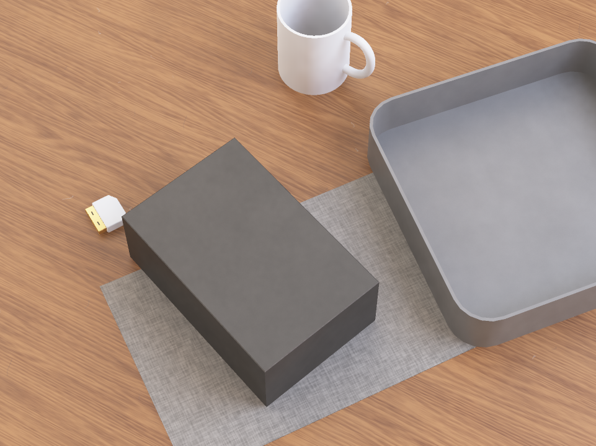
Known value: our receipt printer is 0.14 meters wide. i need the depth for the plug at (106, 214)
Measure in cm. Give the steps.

Physical size ≈ 3.4 cm
Opposite edges: (92, 223), (121, 206)
Size in pixels = √((121 − 92)² + (223 − 206)²) = 34 px
Focal length ≈ 1390 px
Depth = focal length × physical size / size in pixels = 1390 × 3.4 / 34 = 139.0 cm
